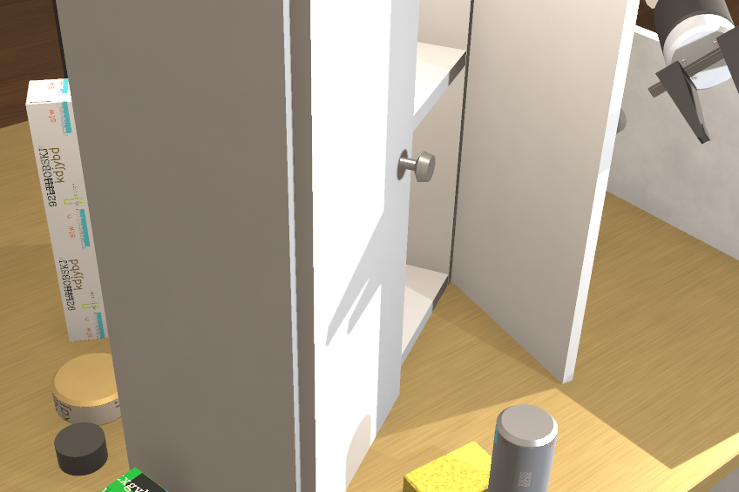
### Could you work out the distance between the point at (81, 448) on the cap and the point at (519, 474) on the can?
Straight line: 42.4 centimeters.

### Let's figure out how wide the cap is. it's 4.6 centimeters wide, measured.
Using the given value, 4.6 centimeters.

